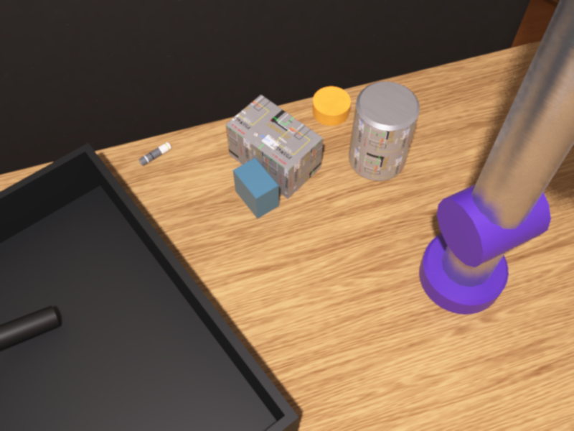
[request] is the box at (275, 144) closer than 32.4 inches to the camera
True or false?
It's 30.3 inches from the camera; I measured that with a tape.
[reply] True
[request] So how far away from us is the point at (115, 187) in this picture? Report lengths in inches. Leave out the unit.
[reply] 28.5
